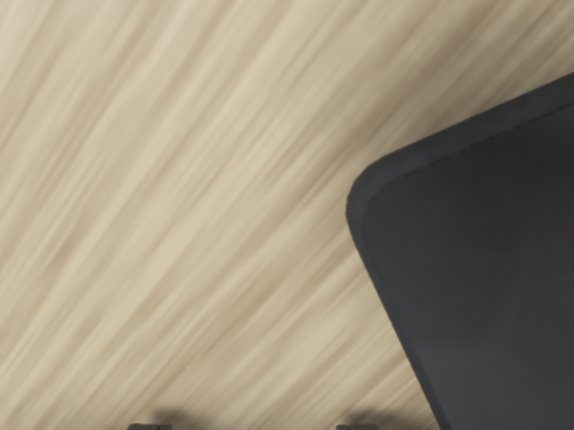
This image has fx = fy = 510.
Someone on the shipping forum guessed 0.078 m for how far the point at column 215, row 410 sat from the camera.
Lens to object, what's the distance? 0.108 m
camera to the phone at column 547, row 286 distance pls 0.089 m
